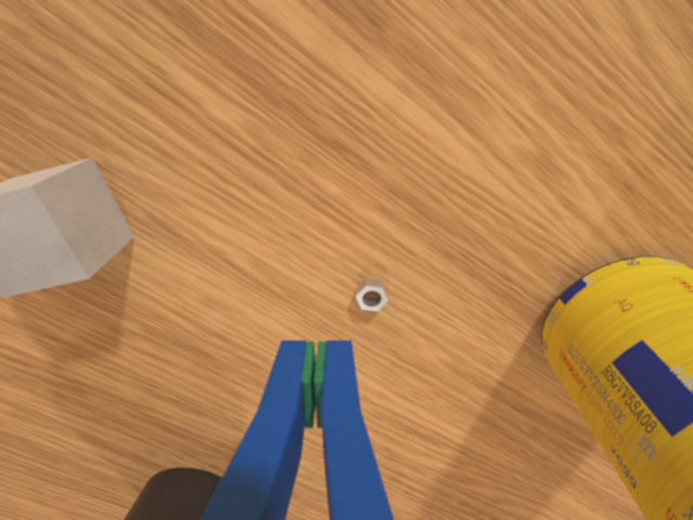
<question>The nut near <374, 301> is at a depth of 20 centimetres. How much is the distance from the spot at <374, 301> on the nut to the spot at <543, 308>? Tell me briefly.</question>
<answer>Straight line: 8.5 centimetres.</answer>
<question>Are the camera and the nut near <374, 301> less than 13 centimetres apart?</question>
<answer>No</answer>
